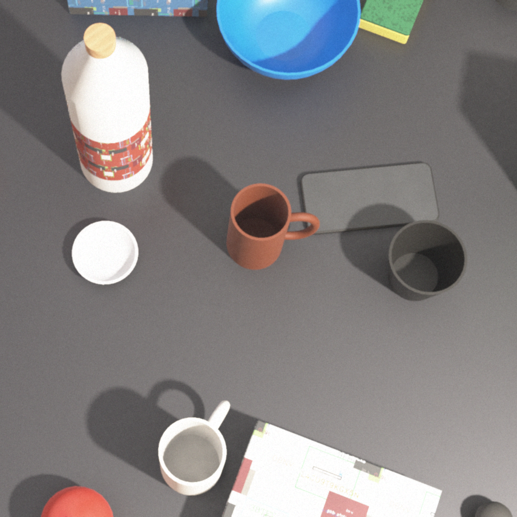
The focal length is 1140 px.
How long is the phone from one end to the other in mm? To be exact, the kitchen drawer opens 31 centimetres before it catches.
158

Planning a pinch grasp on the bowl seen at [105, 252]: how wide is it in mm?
76

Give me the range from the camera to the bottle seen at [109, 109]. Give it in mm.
1142

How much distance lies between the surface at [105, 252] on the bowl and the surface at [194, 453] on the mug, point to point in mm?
256

